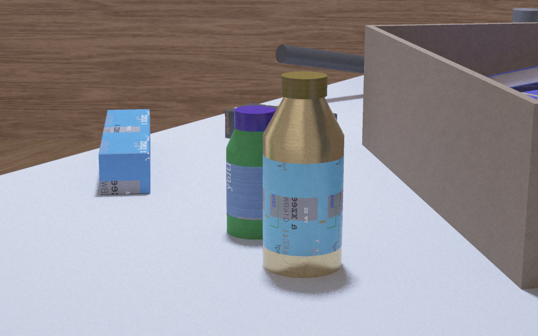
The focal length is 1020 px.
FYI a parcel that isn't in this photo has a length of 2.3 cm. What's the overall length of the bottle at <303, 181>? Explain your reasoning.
Depth ≈ 66.3 cm
Edges: (303, 71), (303, 277)
Size in pixels = 277 - 71 = 206 px
Actual size = depth × size in pixels / focal length = 66.3 × 206 / 1020 = 13.4 cm
